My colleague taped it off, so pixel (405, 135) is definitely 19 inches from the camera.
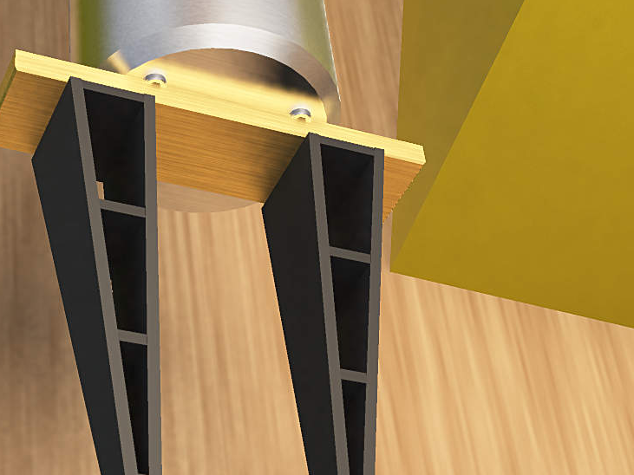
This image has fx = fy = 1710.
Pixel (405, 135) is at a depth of 19 inches.
